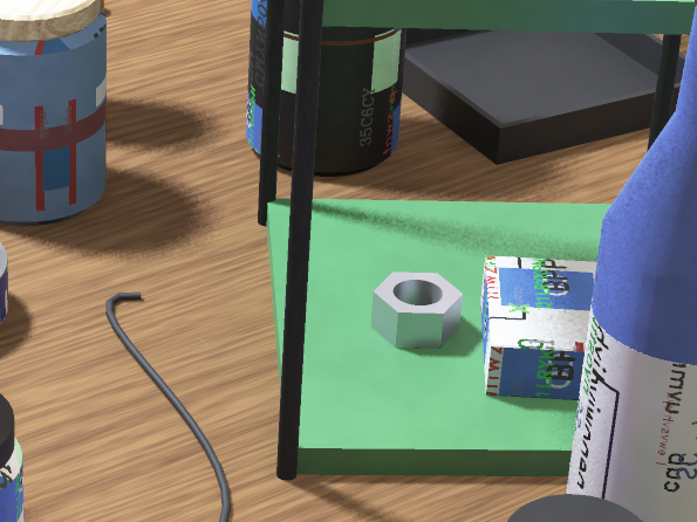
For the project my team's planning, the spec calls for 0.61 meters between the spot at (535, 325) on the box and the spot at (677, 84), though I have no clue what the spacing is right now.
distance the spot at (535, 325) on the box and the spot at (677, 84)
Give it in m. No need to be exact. approx. 0.33 meters
